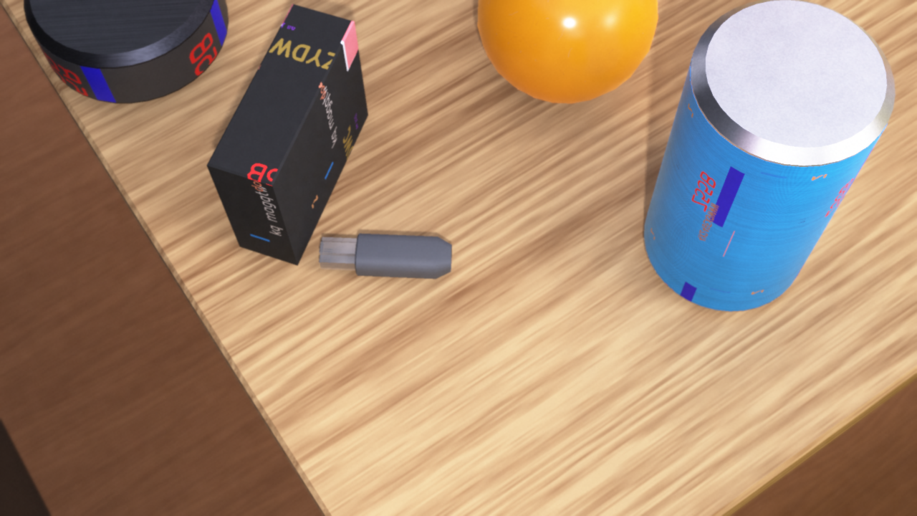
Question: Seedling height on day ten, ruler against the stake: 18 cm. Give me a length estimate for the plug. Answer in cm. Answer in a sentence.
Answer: My estimate is 5.4 cm.

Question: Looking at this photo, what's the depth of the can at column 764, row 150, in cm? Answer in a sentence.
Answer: It's roughly 35.5 cm from the lens.

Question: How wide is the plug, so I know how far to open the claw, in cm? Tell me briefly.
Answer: Maybe 1.7 cm.

